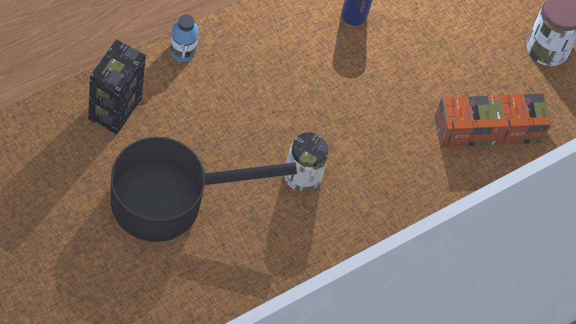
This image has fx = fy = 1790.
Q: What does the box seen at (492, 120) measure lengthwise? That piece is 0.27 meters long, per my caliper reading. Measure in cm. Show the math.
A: Physical size = 27.0 cm (your figure)
Answer: 27.0 cm
